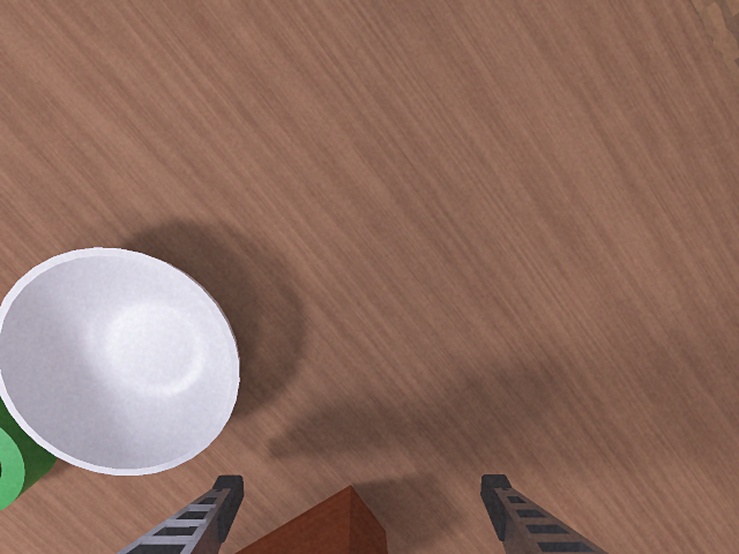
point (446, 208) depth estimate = 164 millimetres
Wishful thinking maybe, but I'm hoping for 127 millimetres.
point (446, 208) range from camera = 164 millimetres
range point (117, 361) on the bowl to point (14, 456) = 55 millimetres
